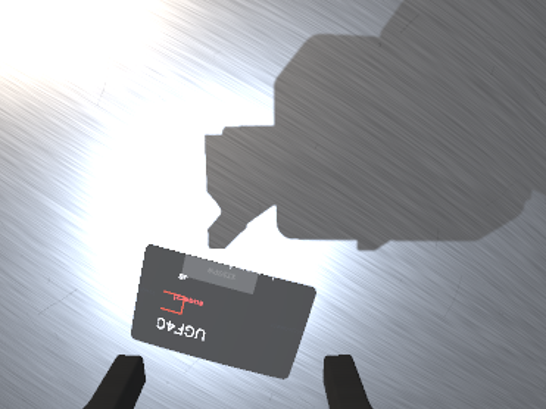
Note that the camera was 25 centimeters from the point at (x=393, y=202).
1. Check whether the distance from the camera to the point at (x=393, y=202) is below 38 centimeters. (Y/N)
Y.
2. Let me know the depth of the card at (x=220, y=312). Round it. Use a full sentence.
The card at (x=220, y=312) has a depth from the camera of 26 centimeters.
